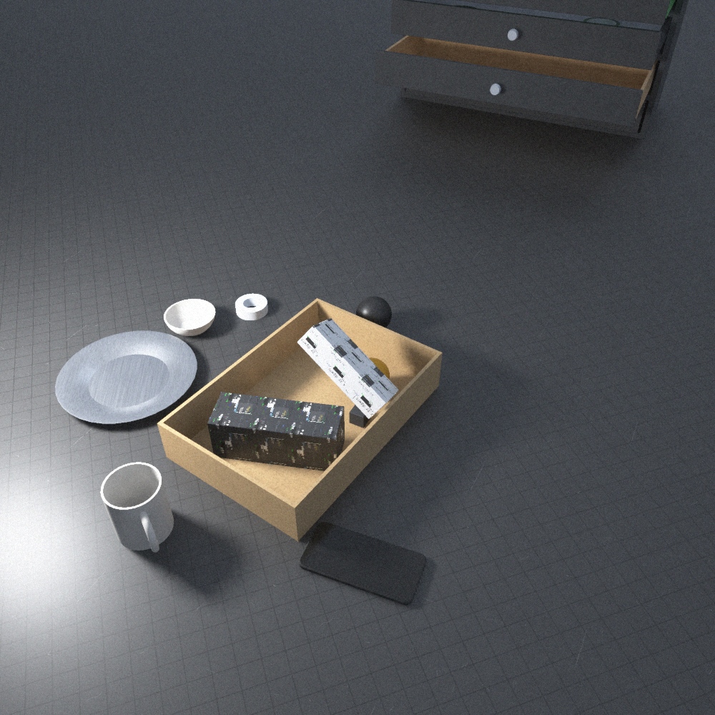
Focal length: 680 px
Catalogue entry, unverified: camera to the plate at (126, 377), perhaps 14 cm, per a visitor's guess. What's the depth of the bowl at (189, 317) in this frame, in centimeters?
130.4
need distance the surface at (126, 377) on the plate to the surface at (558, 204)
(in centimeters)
107.8
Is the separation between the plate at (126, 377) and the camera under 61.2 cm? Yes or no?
no
